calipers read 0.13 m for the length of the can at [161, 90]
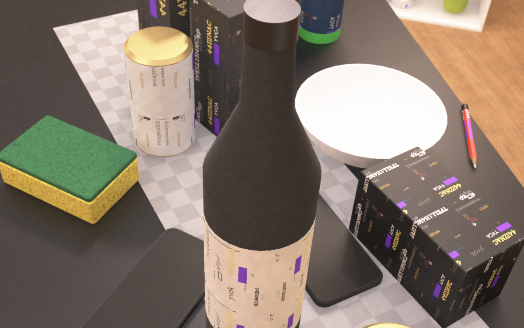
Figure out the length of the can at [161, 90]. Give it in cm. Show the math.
True span = 13.0 cm (as stated)
So the length is 13.0 cm.
